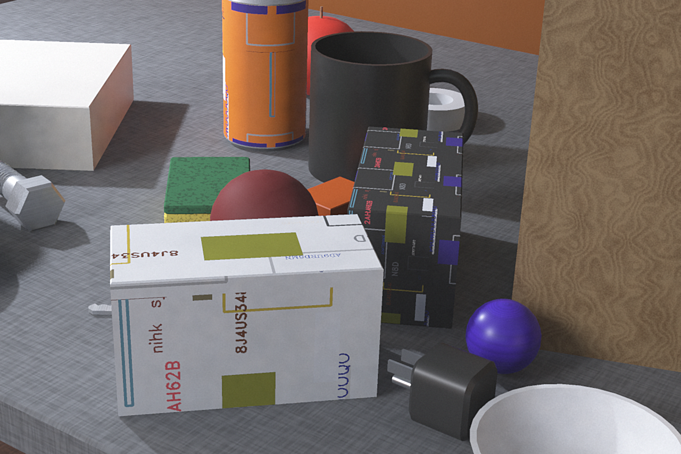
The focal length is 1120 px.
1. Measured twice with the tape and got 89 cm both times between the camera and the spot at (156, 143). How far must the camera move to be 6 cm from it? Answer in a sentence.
That would be 83 cm.
